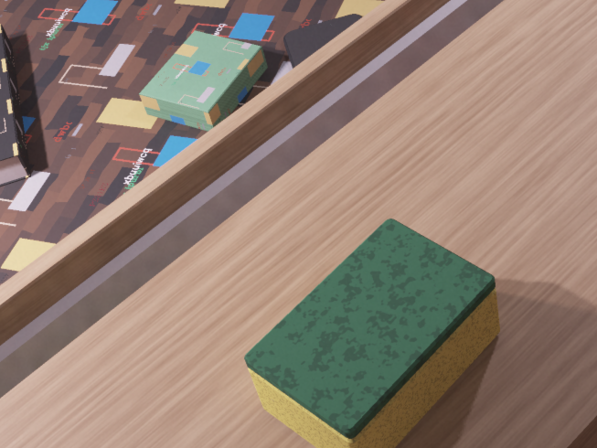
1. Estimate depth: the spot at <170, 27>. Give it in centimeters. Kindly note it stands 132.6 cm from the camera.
132.6 cm
